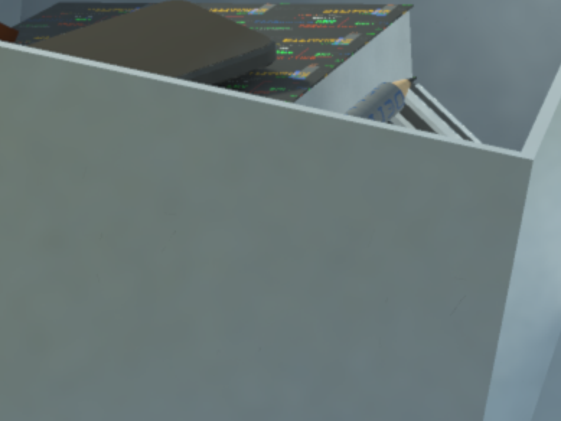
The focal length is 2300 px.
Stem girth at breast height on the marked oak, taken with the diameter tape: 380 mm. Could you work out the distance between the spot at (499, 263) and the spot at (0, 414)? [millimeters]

roughly 181 mm

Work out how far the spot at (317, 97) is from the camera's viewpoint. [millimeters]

roughly 879 mm

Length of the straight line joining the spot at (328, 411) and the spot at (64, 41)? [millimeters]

roughly 222 mm

